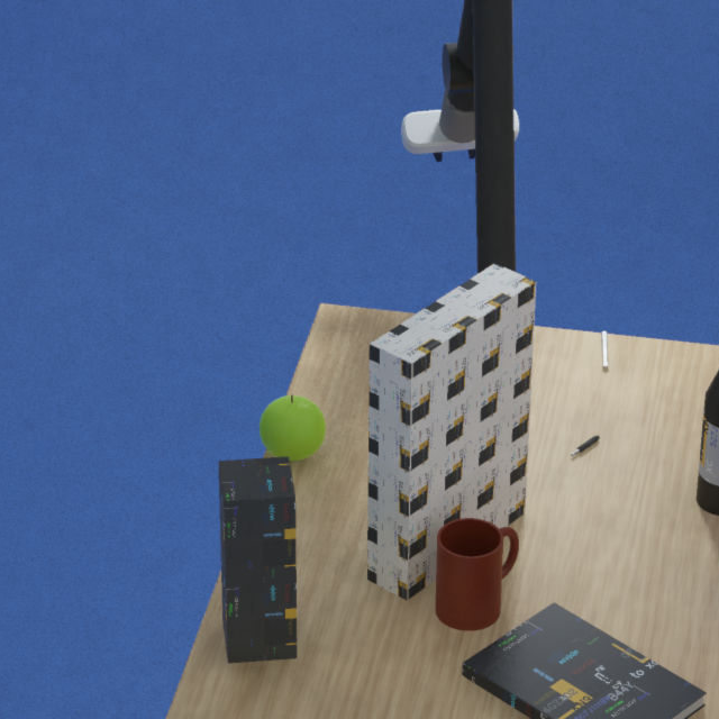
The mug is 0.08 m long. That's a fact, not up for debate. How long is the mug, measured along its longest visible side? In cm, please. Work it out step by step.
Physical span ≈ 8.0 cm (given)
Answer: 8.0 cm
